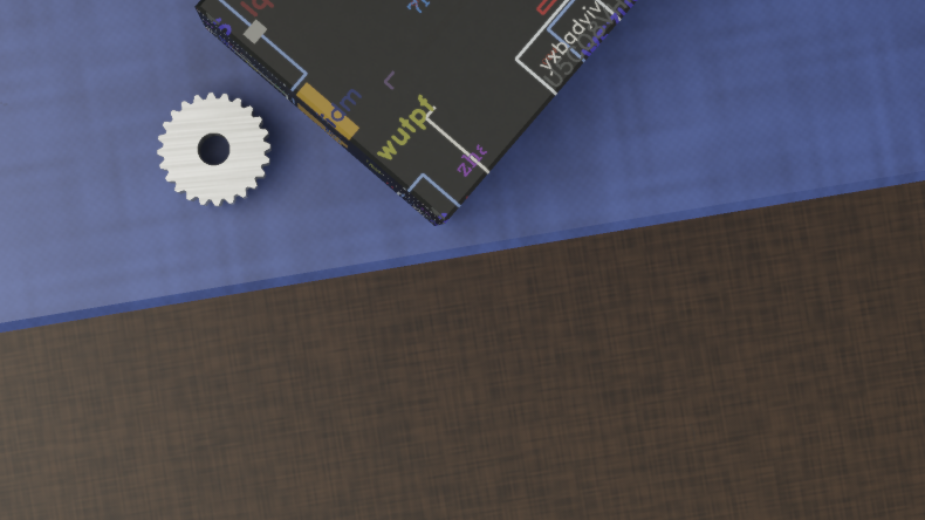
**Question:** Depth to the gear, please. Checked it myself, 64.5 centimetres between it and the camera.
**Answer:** 64.5 centimetres

